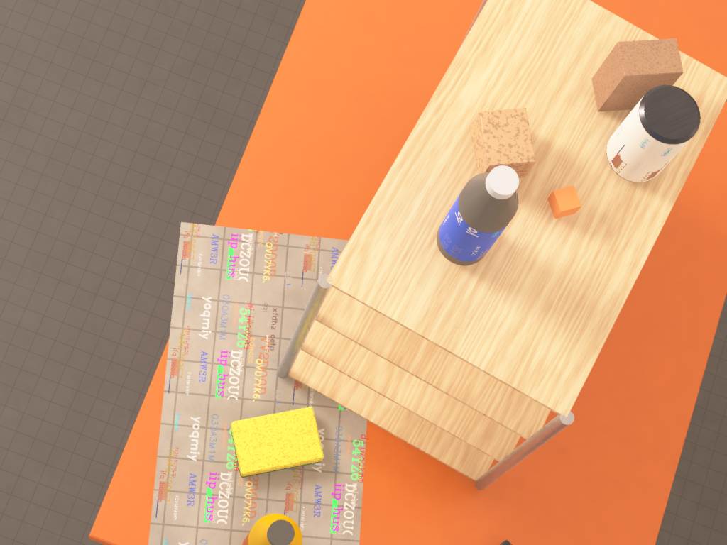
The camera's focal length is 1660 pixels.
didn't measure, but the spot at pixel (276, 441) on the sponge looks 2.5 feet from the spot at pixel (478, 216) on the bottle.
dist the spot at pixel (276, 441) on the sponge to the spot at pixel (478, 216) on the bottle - 1.8 feet.
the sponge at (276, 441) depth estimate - 6.7 feet.
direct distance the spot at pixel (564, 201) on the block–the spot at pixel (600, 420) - 1.6 feet.
